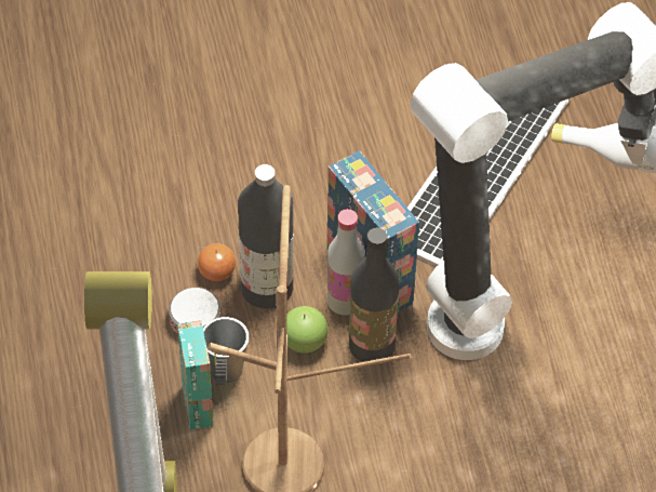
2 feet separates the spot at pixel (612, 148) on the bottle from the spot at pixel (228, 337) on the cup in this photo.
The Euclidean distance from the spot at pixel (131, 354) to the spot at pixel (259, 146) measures 3 feet.
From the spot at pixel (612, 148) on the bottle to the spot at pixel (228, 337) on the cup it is 2 feet.
